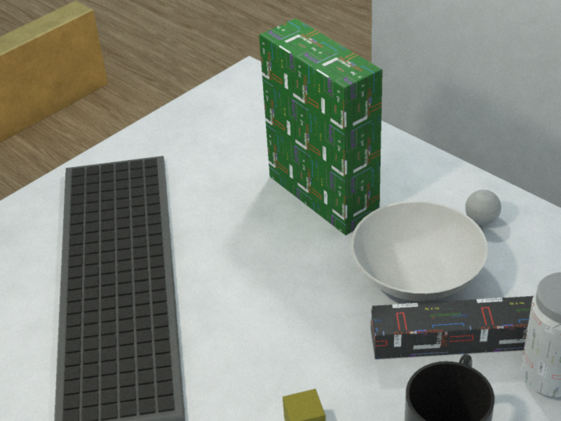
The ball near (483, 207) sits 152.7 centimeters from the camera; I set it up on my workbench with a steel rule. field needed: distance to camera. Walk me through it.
Distance from the camera = 152.7 cm (as stated)
Answer: 152.7 cm
